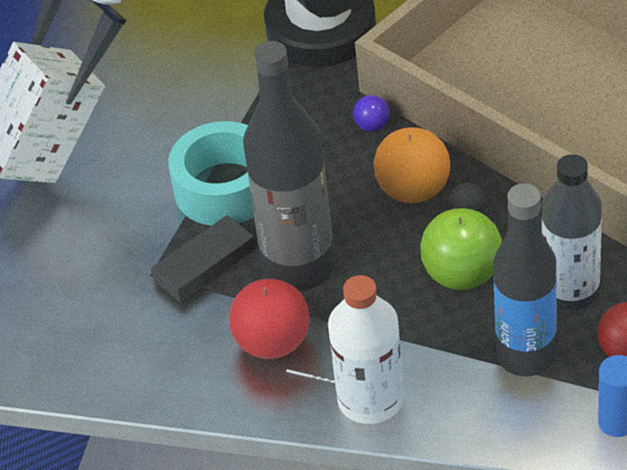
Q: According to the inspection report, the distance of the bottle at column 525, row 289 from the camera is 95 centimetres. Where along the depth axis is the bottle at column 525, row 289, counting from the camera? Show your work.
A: Distance ≈ 95.0 cm (given)
No estimate is needed, so the answer is 95.0 cm.
